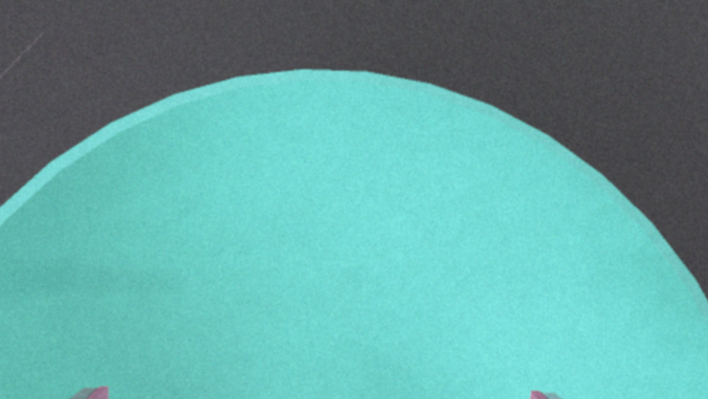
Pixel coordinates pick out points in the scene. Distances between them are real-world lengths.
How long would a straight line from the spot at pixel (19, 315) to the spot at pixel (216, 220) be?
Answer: 5.5 cm.
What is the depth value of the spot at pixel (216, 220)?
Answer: 20.3 cm.
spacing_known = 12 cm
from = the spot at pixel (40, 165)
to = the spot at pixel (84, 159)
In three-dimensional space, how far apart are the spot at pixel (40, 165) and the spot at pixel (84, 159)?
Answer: 12 cm.
